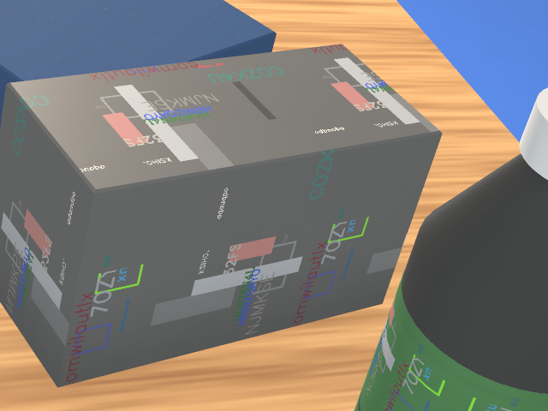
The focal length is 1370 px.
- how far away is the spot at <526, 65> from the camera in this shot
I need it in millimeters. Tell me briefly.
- About 2409mm.
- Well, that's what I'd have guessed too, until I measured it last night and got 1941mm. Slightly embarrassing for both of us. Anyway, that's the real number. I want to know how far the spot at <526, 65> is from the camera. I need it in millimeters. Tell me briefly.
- From what you told me, 1941mm.
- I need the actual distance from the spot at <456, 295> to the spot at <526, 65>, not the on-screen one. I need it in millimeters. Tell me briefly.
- 1712mm
